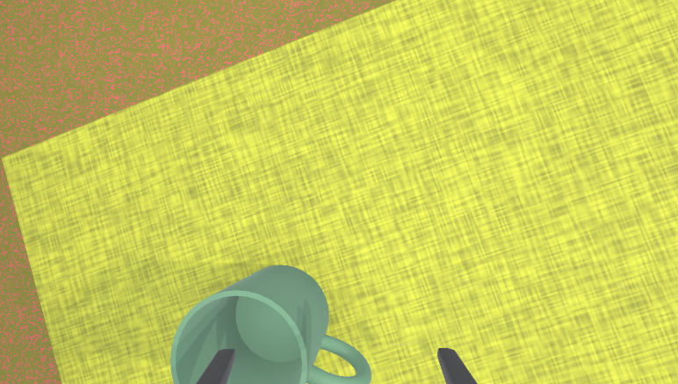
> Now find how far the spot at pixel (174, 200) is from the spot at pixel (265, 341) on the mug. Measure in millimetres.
137 millimetres
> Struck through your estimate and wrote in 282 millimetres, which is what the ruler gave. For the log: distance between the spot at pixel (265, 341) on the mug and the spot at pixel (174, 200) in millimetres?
282 millimetres
